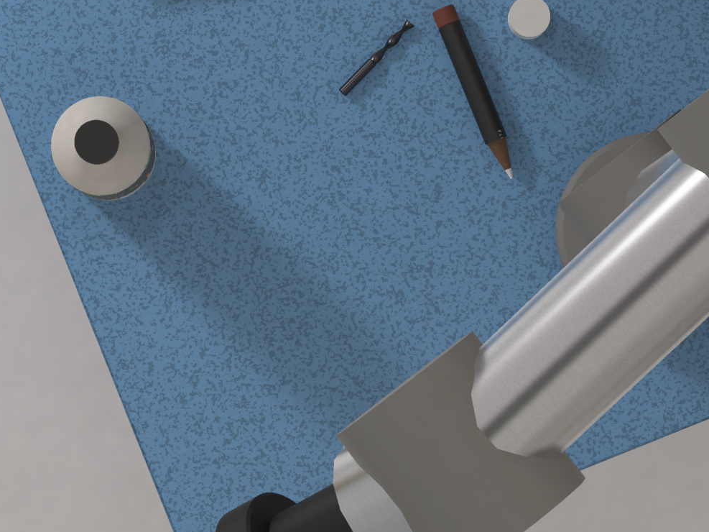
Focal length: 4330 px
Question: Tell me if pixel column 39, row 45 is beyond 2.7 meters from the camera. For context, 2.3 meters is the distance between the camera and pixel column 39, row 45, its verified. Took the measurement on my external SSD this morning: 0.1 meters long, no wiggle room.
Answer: No

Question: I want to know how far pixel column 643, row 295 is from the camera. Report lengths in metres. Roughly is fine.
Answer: 1.9 meters

